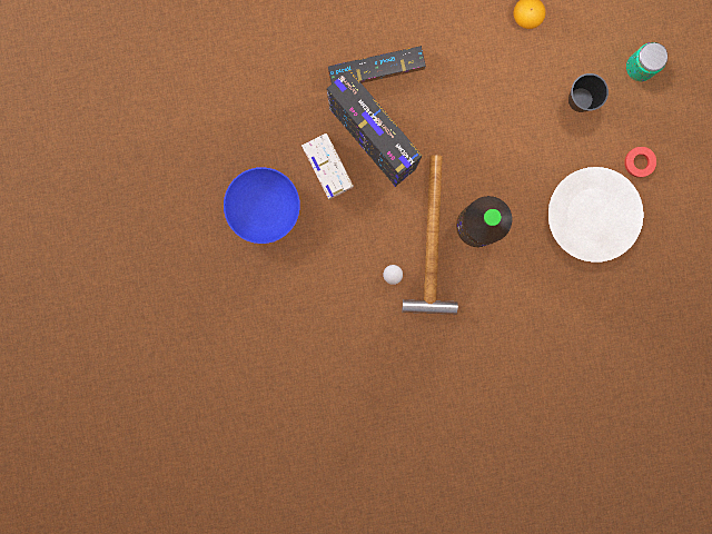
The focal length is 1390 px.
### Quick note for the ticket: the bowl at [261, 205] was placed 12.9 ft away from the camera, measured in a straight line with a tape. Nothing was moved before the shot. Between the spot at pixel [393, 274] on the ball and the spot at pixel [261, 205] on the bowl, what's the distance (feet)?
Straight line: 1.4 ft.

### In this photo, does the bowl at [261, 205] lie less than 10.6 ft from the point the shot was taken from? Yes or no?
No

